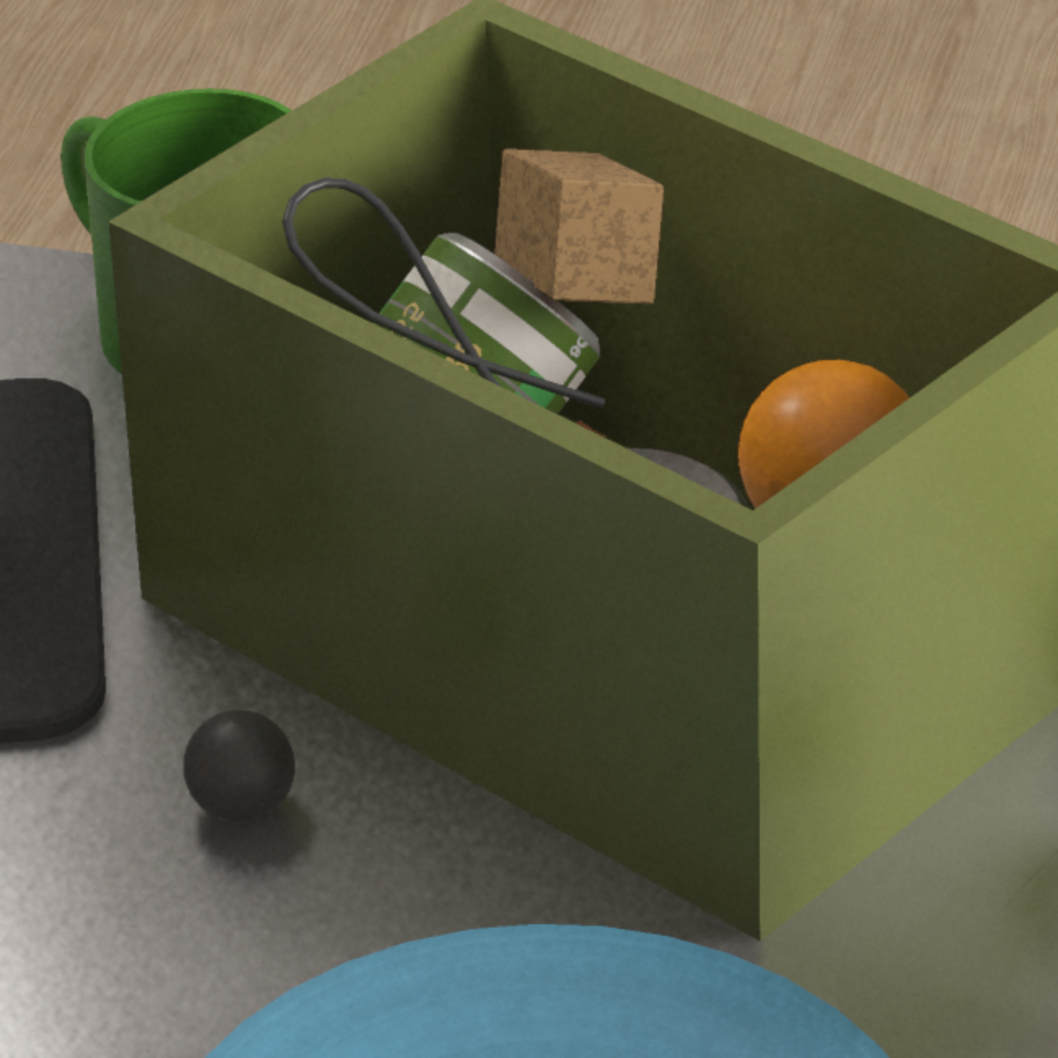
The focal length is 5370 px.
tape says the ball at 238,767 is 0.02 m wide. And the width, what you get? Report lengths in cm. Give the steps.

True span = 2.0 cm, as given
There's nothing to calculate: the width is 2.0 cm.
